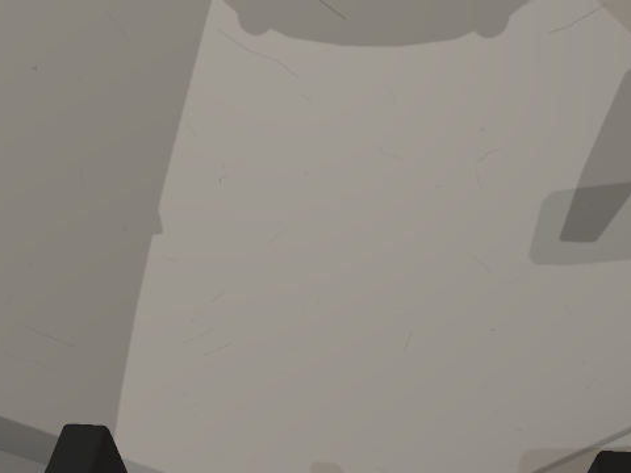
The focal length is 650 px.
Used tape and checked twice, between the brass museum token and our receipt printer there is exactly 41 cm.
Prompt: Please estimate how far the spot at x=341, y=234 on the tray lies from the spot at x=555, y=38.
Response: 6 cm

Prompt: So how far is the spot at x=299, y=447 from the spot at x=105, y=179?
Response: 11 cm

